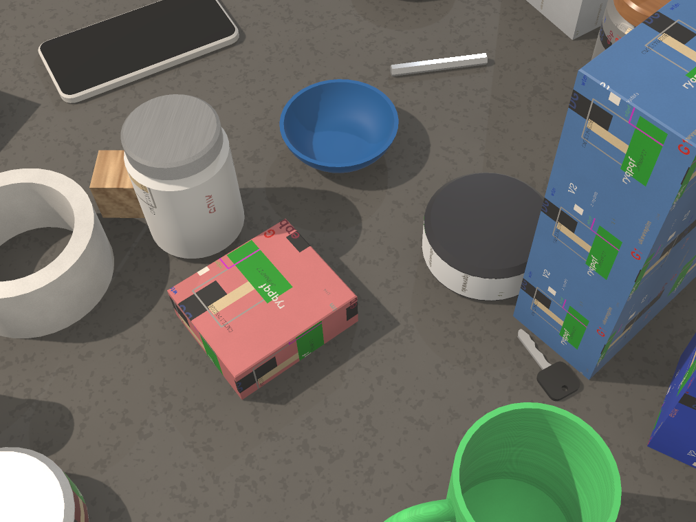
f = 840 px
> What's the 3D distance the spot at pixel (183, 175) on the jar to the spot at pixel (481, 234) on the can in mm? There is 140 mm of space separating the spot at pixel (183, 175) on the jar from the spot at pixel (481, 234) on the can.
140
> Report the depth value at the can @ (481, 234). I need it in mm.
399
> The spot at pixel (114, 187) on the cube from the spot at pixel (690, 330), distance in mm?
289
